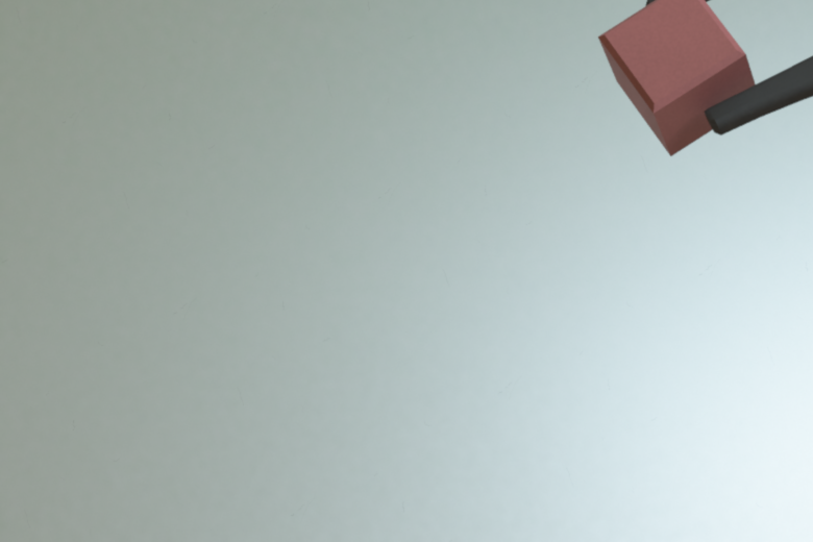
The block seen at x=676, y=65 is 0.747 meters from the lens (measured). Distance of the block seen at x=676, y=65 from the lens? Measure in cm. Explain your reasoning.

Depth ≈ 74.7 cm (as stated)
Answer: 74.7 cm
